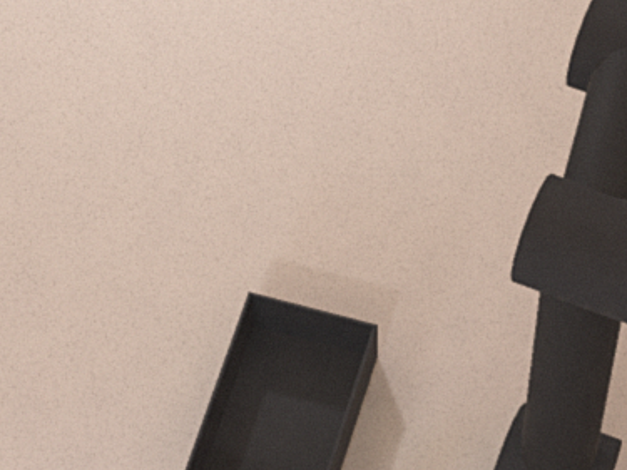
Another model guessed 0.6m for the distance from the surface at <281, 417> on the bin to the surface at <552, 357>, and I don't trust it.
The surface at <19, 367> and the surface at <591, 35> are 0.9m apart.
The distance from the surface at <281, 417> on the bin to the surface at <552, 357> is 0.5m.
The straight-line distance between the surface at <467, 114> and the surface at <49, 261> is 0.6m.
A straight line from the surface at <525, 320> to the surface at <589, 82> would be 0.6m long.
